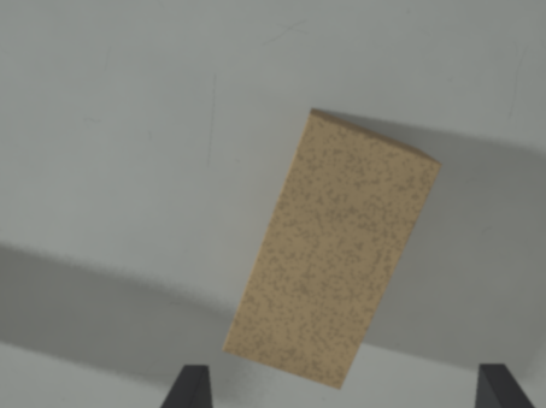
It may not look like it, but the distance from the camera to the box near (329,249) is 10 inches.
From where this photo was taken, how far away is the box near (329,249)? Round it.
10 inches

